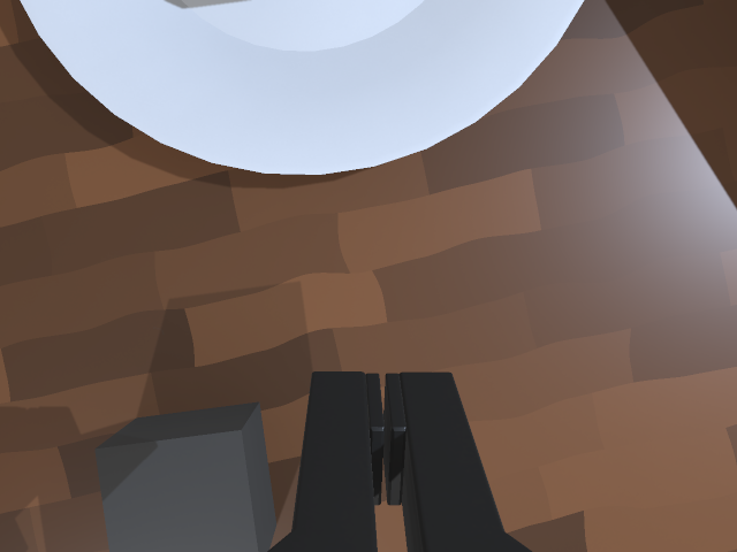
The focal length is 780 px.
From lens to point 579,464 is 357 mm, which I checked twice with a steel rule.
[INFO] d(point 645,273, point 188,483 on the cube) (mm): 217
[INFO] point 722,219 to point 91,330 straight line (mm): 288
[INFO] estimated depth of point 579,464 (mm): 357
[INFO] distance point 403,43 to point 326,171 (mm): 68
